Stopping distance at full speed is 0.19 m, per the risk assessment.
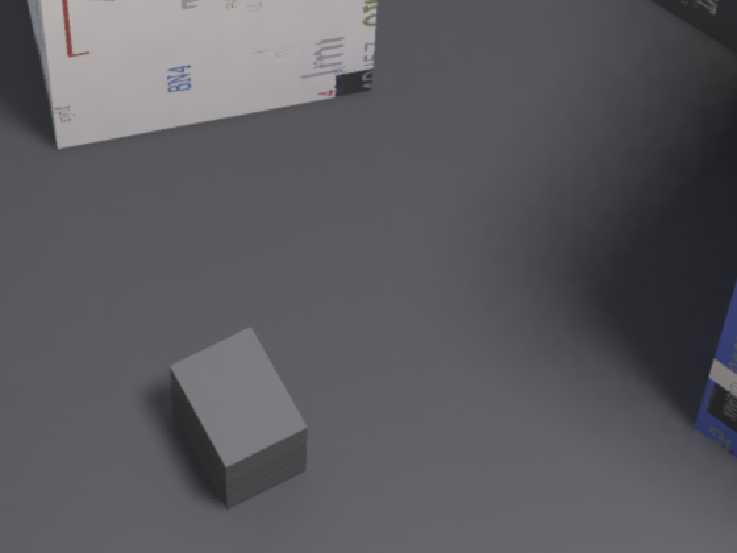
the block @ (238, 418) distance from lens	0.815 m
